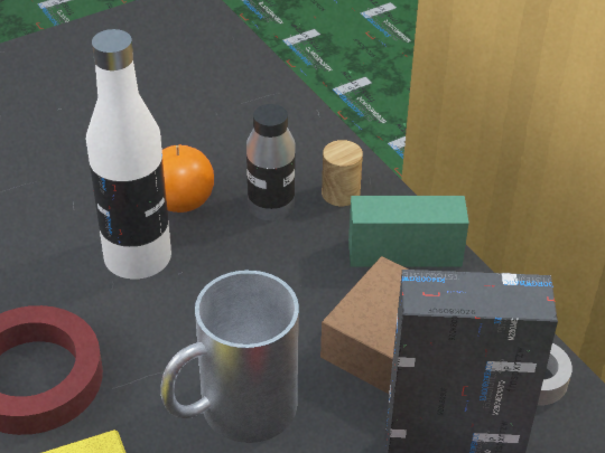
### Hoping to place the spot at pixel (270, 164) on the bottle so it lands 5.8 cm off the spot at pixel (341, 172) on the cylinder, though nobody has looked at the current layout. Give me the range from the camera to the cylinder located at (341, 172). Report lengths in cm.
approximately 107.6 cm

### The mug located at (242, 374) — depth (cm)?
approximately 85.5 cm

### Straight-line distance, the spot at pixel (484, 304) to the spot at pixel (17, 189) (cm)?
approximately 52.7 cm

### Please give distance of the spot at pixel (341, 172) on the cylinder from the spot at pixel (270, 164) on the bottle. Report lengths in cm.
approximately 7.1 cm

